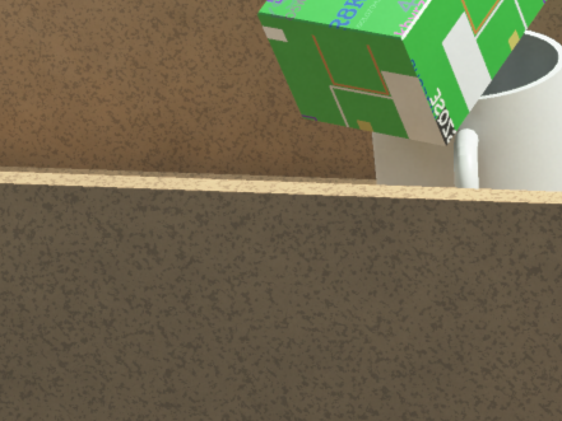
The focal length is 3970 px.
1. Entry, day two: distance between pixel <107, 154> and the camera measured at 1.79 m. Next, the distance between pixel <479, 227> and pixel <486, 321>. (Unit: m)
0.03 m
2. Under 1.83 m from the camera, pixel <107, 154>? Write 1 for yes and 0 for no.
1
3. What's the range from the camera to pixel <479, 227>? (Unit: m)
1.32 m
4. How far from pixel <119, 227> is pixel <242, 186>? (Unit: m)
0.05 m
